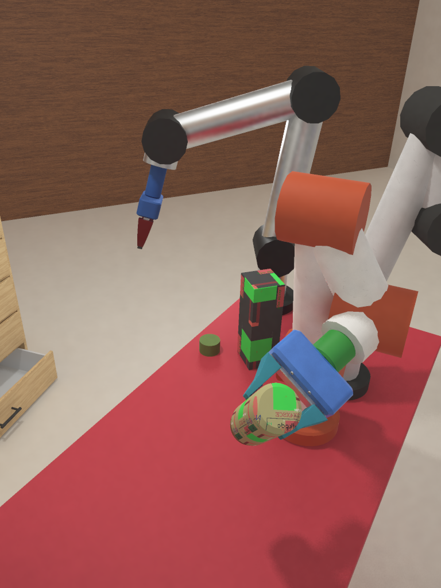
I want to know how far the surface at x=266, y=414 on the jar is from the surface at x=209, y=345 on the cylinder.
59.6 cm
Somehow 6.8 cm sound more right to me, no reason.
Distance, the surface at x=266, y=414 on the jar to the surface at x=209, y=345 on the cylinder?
59.6 cm
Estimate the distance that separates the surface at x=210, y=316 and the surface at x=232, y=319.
124.8 cm
